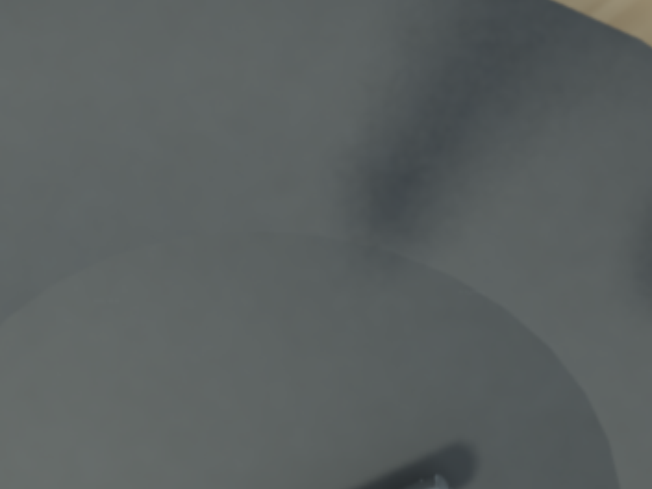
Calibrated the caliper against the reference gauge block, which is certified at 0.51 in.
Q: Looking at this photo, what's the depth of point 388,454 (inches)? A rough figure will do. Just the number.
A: 8
